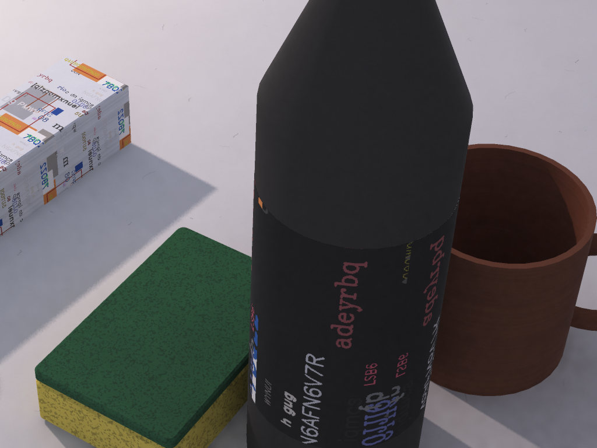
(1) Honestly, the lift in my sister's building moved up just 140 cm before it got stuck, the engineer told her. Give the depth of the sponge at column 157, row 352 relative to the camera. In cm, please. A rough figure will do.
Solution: Approximately 60 cm
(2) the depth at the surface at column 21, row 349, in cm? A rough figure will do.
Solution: Approximately 64 cm
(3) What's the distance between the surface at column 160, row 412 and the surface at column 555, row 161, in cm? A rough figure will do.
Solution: Approximately 21 cm
